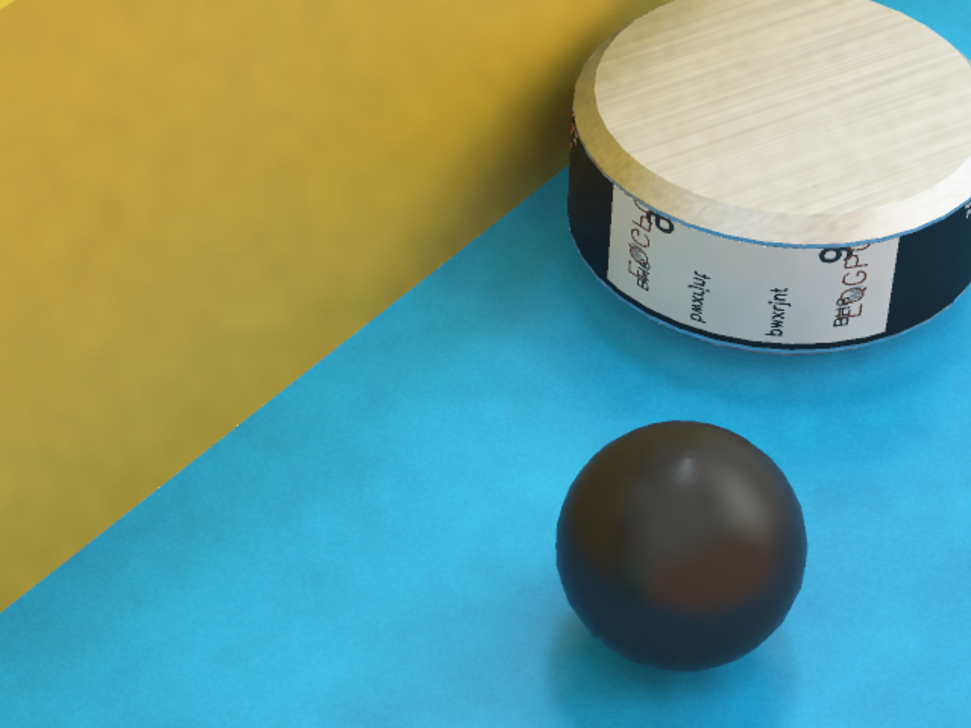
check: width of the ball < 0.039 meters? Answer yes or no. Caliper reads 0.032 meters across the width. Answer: yes
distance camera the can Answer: It's 0.415 meters away.
